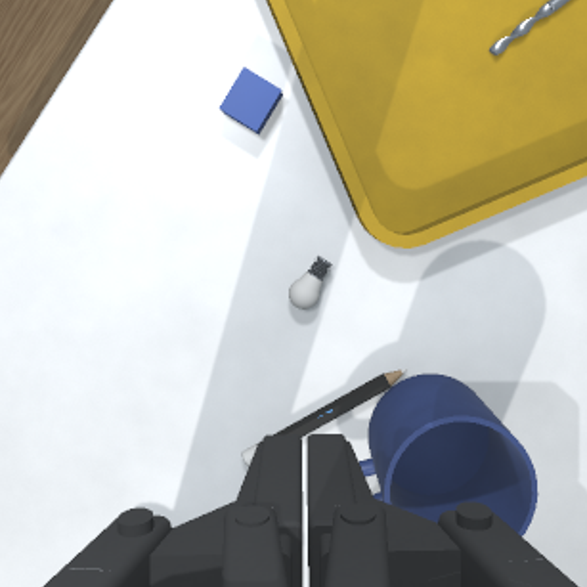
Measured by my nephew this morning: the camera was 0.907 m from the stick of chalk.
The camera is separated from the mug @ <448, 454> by 0.436 m.
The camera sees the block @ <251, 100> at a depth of 0.387 m.
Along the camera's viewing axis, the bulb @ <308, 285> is 0.408 m out.
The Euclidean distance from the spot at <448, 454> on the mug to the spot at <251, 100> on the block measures 0.255 m.
